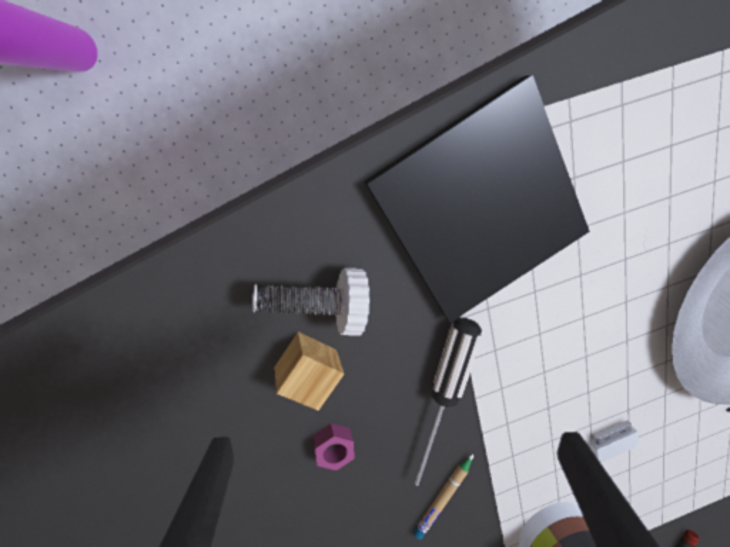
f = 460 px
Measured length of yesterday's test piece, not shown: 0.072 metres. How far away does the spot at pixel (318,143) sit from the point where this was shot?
1.161 metres.
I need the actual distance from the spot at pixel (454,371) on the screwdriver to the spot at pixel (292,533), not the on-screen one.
0.181 metres.
